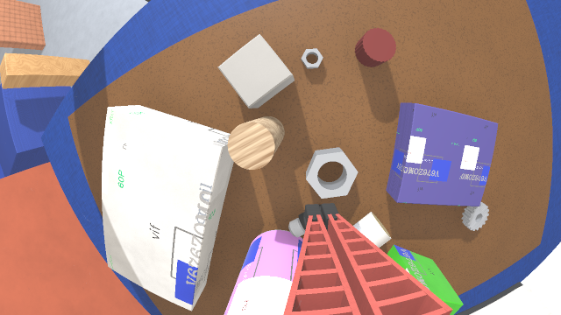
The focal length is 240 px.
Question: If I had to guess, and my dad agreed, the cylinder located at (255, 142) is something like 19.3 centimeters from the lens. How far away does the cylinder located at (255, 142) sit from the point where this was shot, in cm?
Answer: 13.9 centimeters

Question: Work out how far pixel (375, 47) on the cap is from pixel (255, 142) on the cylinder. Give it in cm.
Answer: 11.7 centimeters

